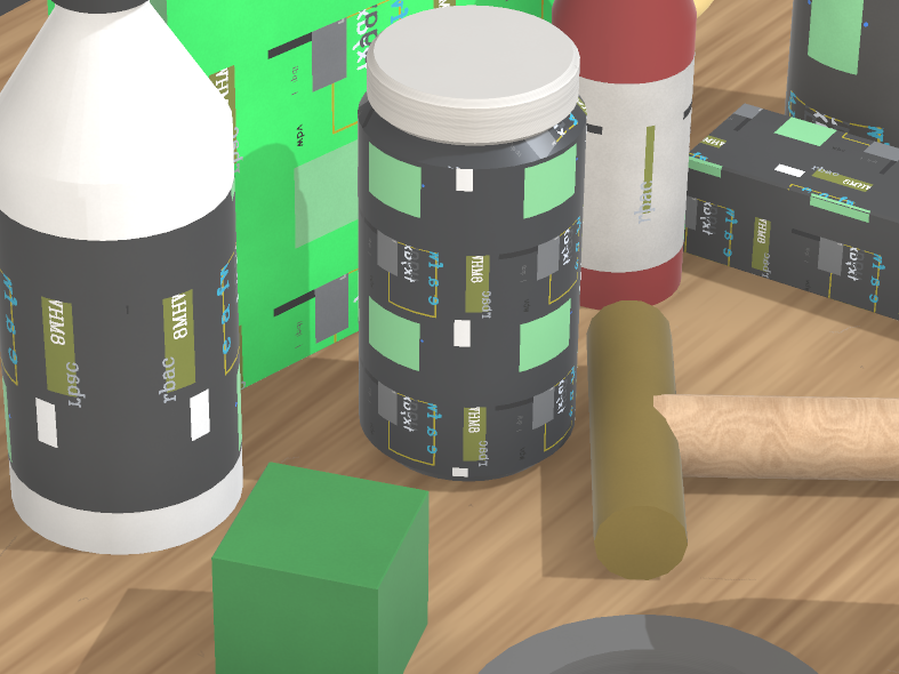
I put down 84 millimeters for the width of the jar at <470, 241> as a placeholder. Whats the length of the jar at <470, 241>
141 millimeters

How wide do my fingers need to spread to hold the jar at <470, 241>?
66 millimeters

